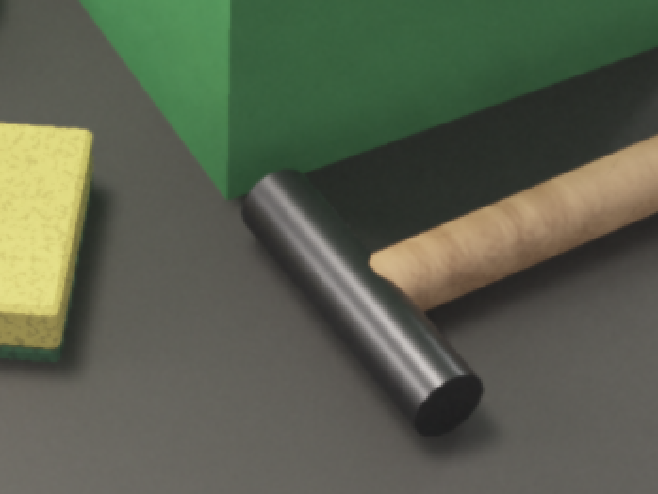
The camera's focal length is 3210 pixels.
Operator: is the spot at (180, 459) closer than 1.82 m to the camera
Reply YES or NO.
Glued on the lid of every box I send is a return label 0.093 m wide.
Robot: YES.
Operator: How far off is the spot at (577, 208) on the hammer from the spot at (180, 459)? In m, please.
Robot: Approximately 0.166 m.
